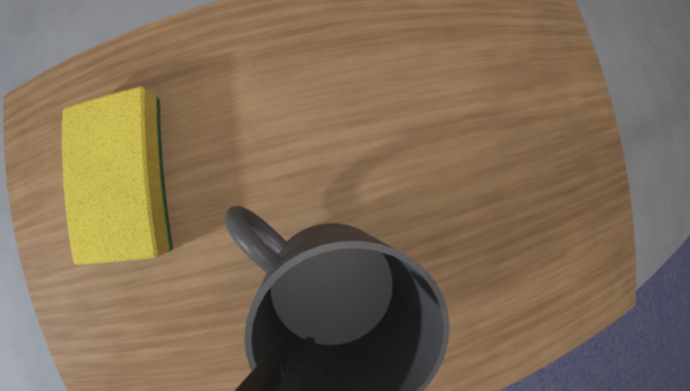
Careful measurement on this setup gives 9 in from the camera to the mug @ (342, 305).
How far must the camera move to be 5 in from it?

4 in.

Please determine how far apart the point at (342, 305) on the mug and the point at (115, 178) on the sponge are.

7 in.

